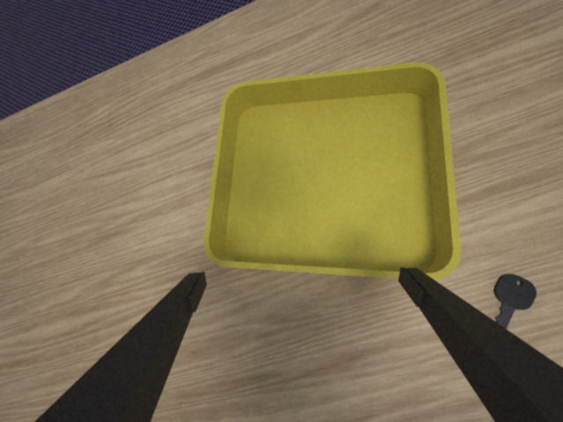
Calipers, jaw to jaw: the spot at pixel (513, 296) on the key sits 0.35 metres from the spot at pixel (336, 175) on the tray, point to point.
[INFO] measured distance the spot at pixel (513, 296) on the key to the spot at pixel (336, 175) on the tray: 0.35 metres.
